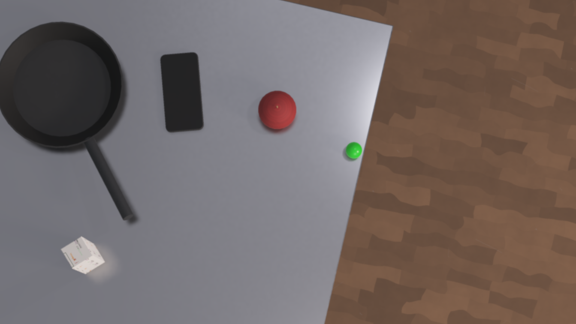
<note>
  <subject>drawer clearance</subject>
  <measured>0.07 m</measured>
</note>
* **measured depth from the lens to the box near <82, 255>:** 3.02 m.
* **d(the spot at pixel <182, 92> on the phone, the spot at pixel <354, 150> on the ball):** 0.34 m.
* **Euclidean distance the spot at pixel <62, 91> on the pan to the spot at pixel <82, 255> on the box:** 0.39 m.
